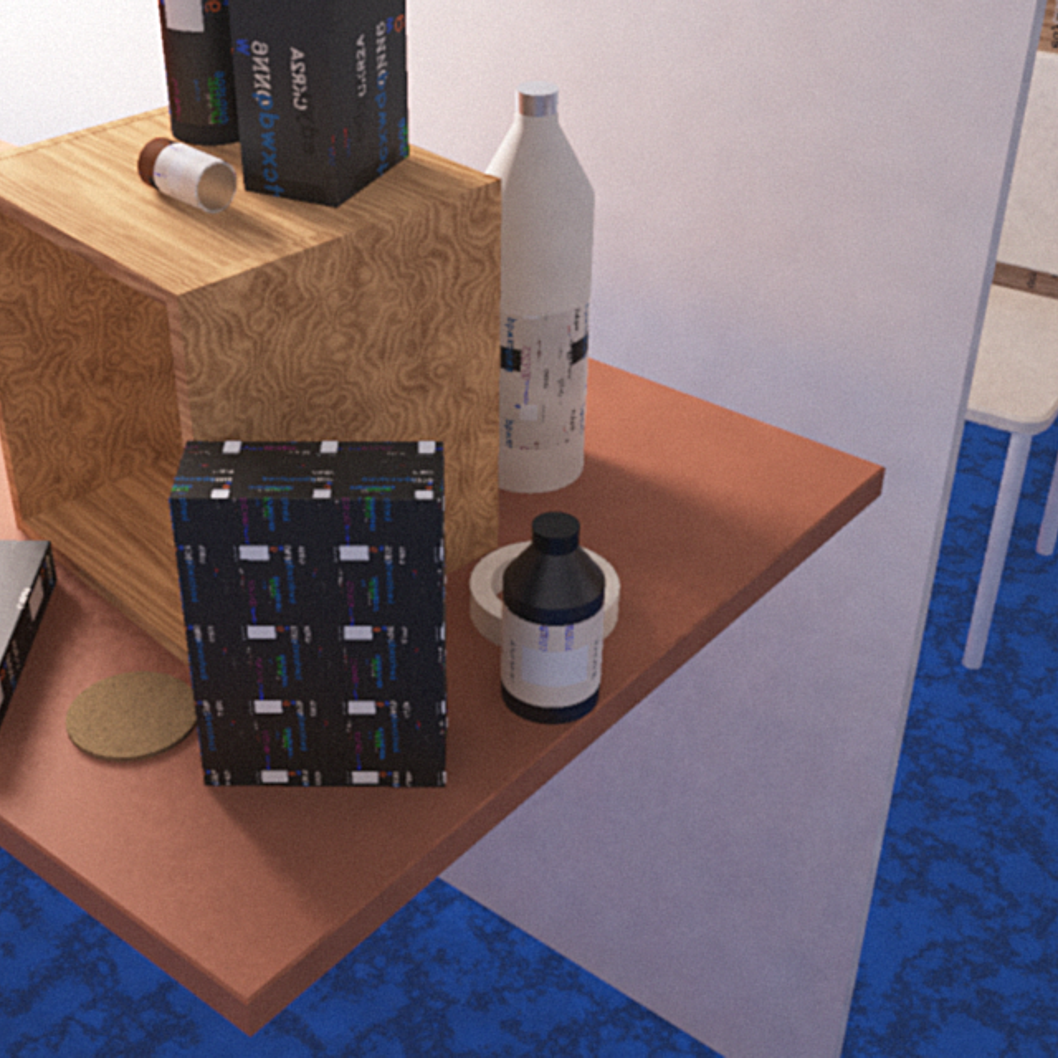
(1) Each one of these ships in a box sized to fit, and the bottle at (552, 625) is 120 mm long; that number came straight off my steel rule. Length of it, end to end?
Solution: 120 mm
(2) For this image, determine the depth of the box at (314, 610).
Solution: 783 mm
